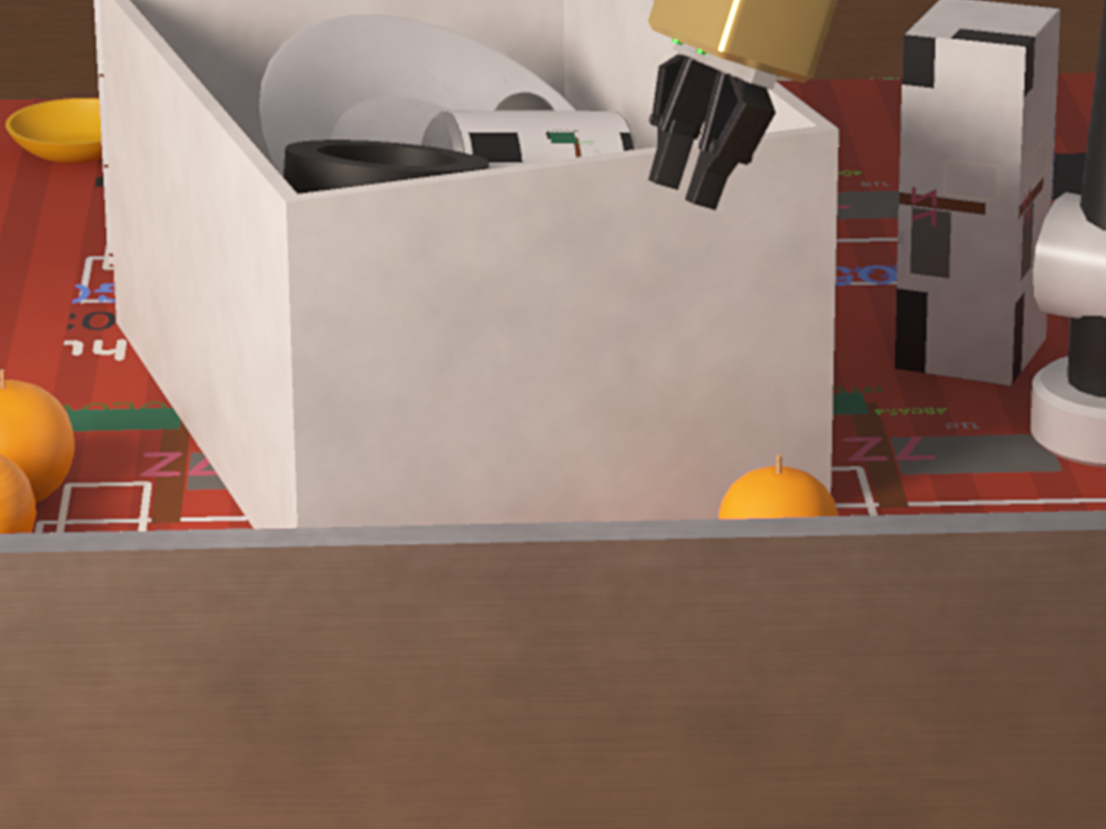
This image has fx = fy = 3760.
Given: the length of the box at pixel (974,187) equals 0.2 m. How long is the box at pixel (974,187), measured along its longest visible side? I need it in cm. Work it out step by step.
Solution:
True size = 20.0 cm (from the question)
No estimate is needed, so the answer is 20.0 cm.
